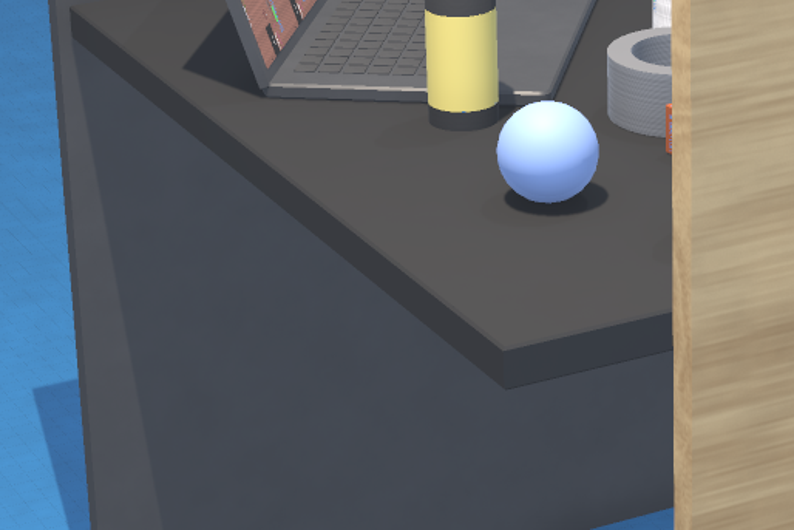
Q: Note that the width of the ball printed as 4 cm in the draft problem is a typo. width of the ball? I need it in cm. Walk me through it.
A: Depth ~ 208.1 cm
Endpoints: (498, 151), (597, 151)
Span in the image = 597 - 498 = 99 px
Focal length ~ 3090 px
True span = depth * span in the image / focal length = 208.1 * 99 / 3090 = 6.7 cm
